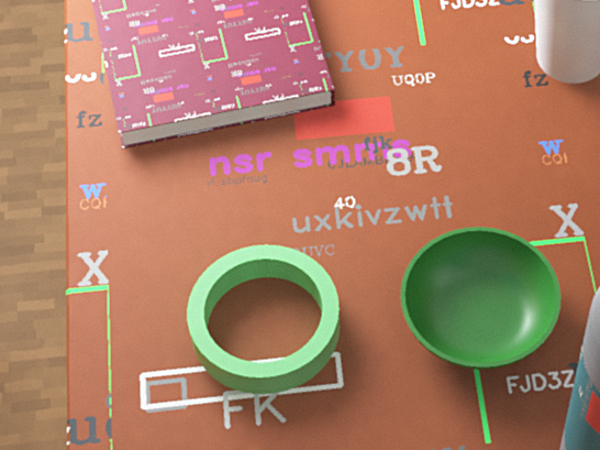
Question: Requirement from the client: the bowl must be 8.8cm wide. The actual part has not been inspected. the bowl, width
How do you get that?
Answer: Distance: about 102.1 cm
Edges: (401, 298), (559, 298)
Size in pixels = 559 - 401 = 158 px
Focal length: about 1570 px
Real size = distance * size in pixels / focal length = 102.1 * 158 / 1570 = 10.3 cm
